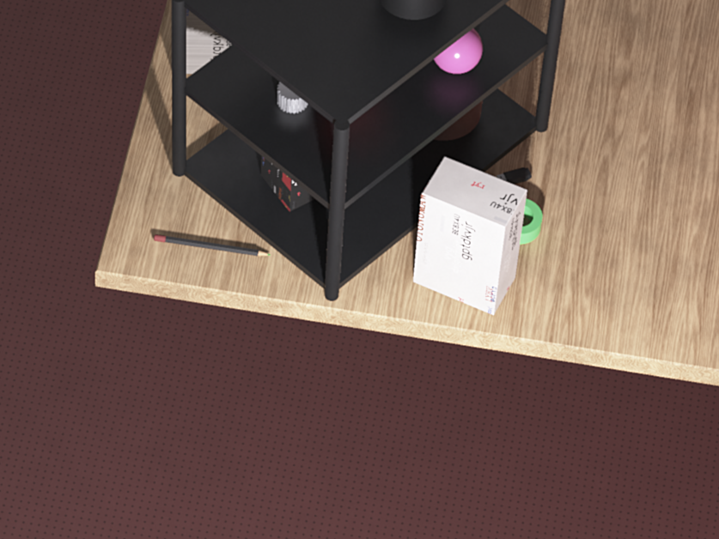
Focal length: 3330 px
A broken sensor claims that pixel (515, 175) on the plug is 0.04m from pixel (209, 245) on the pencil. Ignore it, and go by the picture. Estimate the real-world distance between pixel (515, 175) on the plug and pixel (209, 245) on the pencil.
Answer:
0.37m.
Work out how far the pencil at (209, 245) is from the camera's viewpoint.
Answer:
3.76m.
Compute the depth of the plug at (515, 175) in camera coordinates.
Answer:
3.83m.
